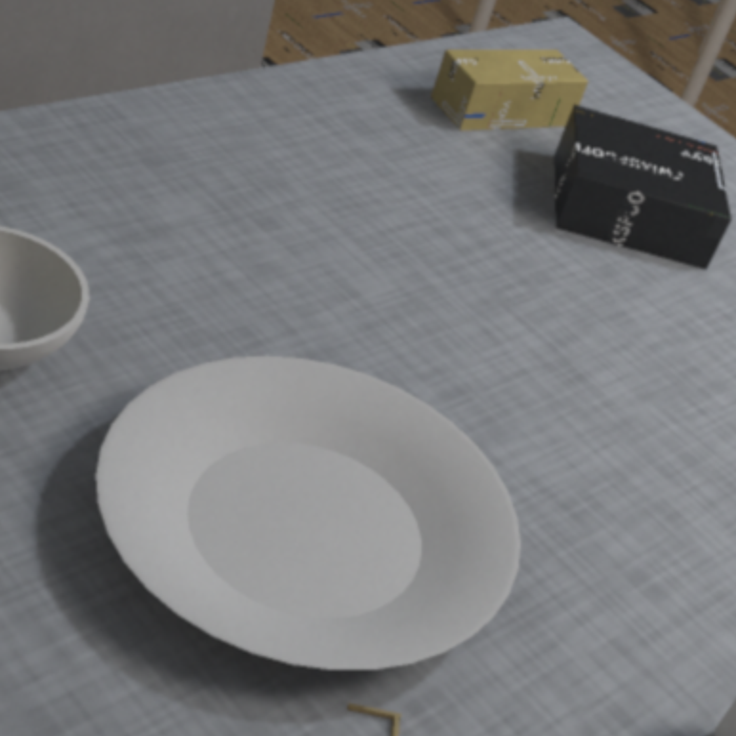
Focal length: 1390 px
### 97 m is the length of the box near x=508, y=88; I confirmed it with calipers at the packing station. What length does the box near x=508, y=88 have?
It looks closer to 97 mm, so I'd double-check that 97 m.

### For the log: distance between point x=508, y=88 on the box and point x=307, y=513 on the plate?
Approx. 384 mm.

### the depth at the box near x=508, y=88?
Approx. 852 mm.

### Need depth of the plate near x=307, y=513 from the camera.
Approx. 581 mm.

